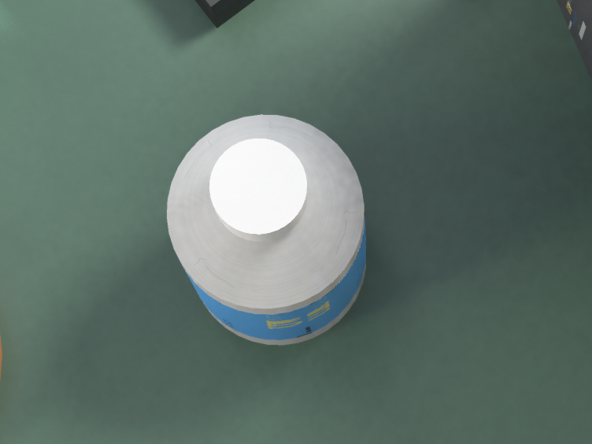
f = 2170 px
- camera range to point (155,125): 80.8 cm
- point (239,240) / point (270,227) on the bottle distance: 2 cm
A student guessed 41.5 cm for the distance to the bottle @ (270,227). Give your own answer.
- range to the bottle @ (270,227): 66.4 cm
